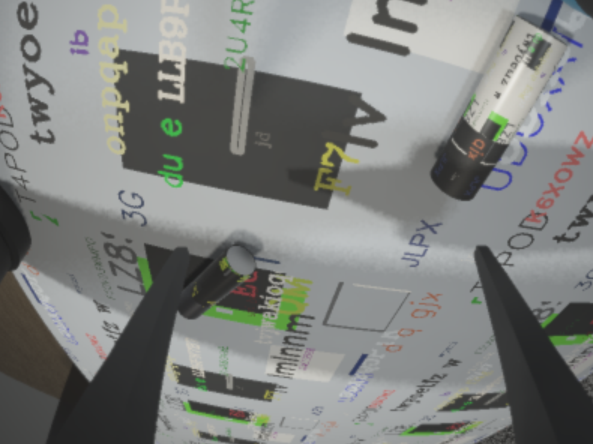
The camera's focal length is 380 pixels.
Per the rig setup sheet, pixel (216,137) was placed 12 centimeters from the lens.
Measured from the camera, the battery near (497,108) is 8.6 centimeters away.
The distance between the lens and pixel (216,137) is 12 centimeters.
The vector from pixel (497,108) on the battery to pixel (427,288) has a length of 10.1 centimeters.
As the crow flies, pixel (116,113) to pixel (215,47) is 4.5 centimeters.
